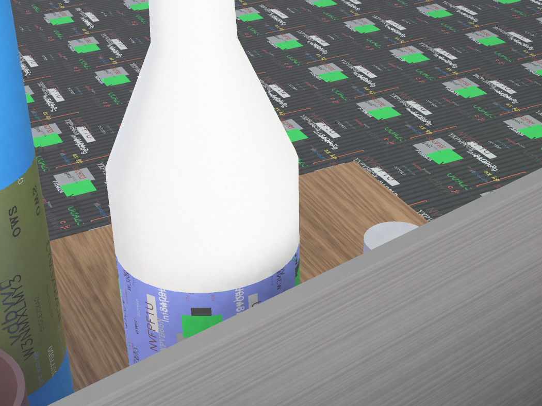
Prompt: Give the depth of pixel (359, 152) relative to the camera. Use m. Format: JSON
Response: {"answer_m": 2.135}

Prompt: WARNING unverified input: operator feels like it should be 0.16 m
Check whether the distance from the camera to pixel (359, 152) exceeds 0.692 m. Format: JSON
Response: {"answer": true}

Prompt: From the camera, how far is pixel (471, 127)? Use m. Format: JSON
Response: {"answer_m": 2.226}

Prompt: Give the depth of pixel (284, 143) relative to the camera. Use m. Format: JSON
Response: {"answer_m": 0.385}

